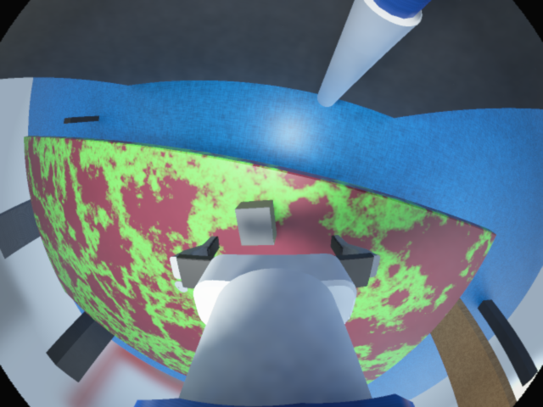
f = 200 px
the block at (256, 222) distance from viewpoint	22.7 centimetres
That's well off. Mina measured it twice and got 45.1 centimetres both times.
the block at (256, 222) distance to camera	45.1 centimetres
